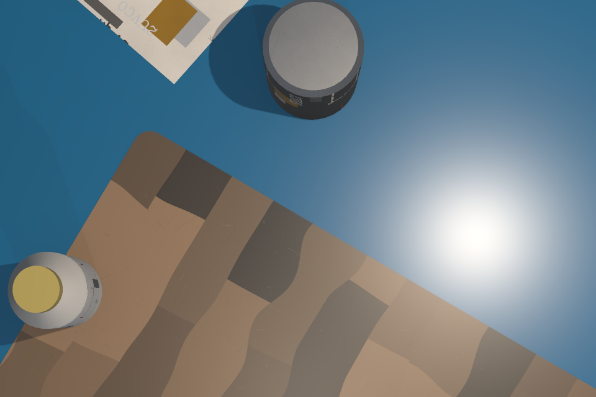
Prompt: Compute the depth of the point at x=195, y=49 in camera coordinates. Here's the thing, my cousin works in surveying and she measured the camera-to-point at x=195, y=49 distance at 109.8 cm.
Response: 109.8 cm

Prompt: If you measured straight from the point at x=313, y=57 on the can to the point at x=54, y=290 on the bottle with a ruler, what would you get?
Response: 22.3 cm

